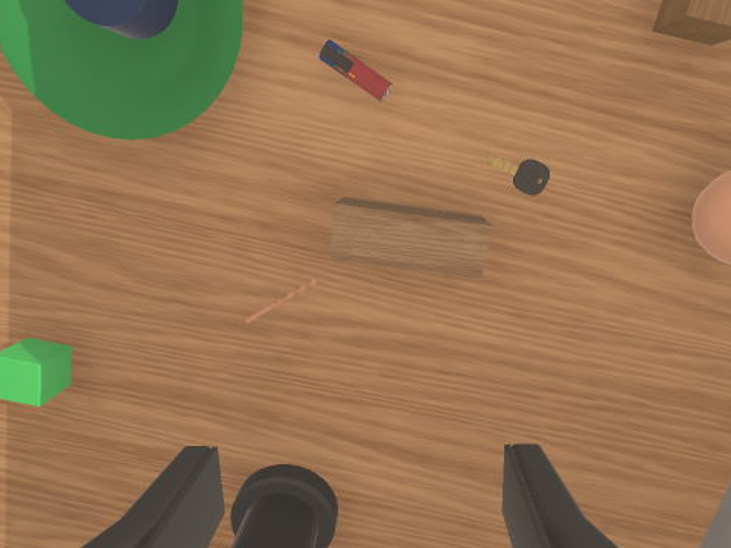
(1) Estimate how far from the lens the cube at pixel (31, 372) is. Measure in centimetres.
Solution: approximately 37.1 cm
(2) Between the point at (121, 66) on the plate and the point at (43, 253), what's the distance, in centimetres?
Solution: approximately 15.7 cm
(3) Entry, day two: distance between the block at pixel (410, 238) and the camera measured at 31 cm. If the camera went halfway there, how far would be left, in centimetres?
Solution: 15.5 cm
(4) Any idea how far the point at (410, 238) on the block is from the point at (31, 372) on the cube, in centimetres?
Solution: approximately 30.1 cm
